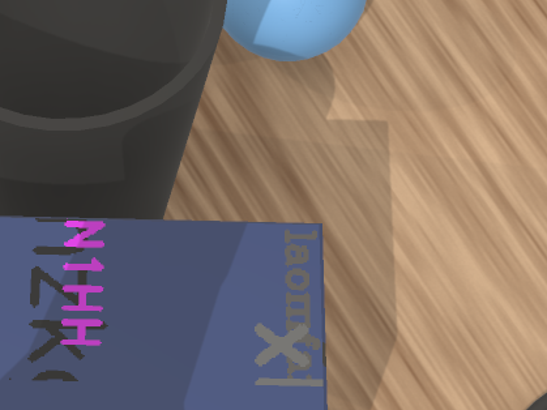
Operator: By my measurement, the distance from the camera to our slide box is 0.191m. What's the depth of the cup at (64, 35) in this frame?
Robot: 0.533m
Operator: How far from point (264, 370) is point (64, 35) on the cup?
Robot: 0.135m
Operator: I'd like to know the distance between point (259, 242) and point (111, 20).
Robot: 0.102m
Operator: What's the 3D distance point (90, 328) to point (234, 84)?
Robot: 0.153m
